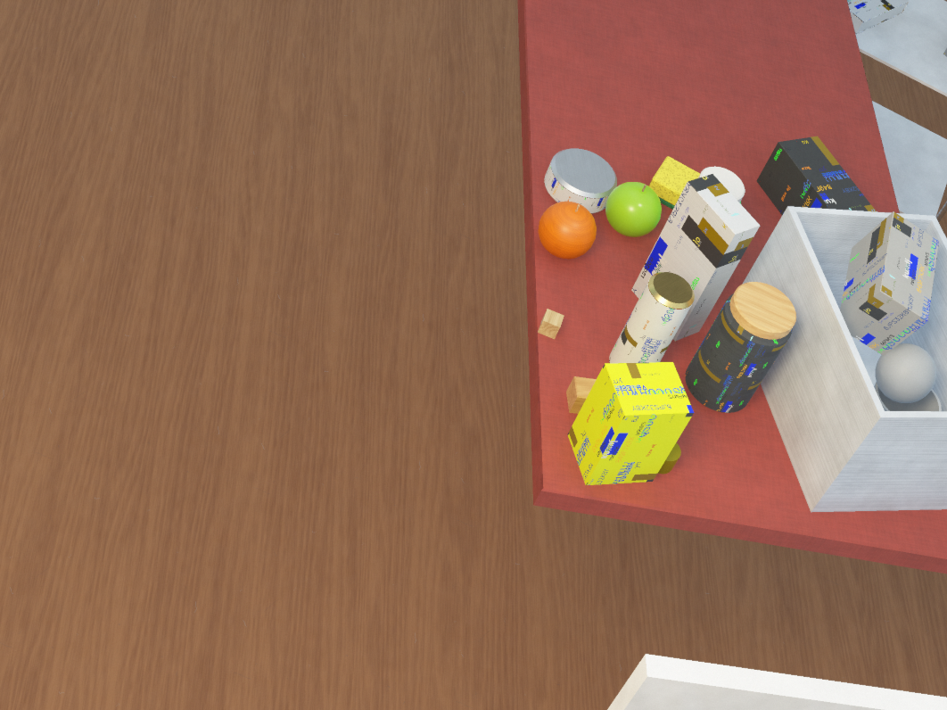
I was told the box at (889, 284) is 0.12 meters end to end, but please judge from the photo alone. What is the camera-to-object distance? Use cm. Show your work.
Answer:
Real size ≈ 15.3 cm
Edges: (877, 351), (902, 217)
Size in pixels = √((902 − 877)² + (351 − 217)²) = 136 px
Focal length ≈ 1660 px
Depth = focal length × real size ÷ size in pixels = 1660 × 15.3 ÷ 136 = 186.8 cm
